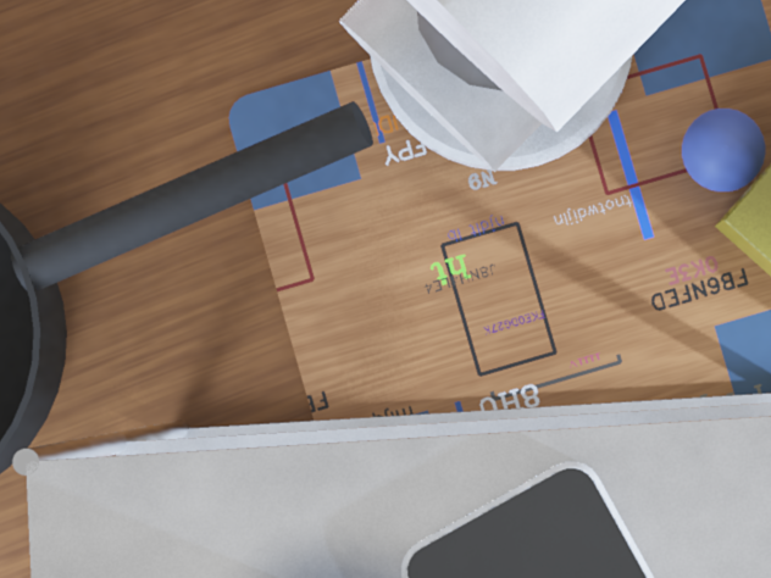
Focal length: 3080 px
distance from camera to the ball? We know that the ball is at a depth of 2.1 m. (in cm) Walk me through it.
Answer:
Depth = 210.0 cm, as given
No estimate is needed, so the answer is 210.0 cm.
